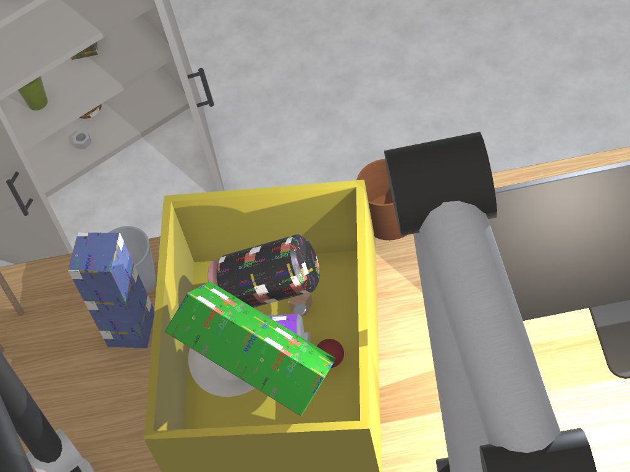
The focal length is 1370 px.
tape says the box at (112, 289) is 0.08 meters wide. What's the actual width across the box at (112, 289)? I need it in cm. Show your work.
Actual size = 8.0 cm, as given
So the width is 8.0 cm.
